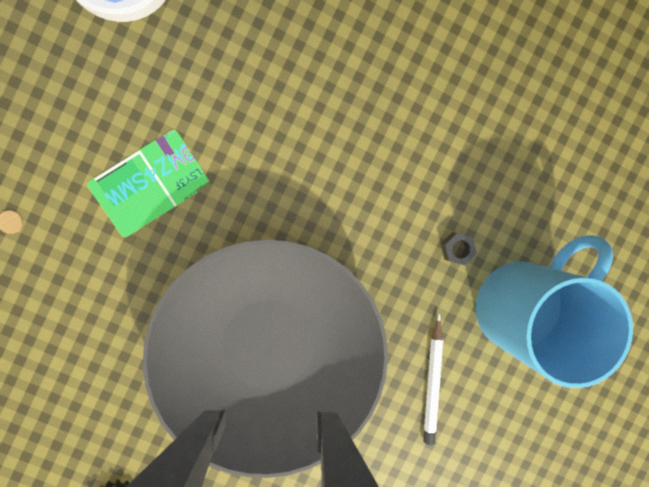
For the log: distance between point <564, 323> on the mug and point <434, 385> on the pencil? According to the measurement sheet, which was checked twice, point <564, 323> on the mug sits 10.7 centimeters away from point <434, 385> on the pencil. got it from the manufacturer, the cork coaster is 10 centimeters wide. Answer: 10.7 centimeters
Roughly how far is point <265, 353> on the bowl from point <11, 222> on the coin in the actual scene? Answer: 19.4 centimeters
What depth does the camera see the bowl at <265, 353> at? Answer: 37.2 centimeters
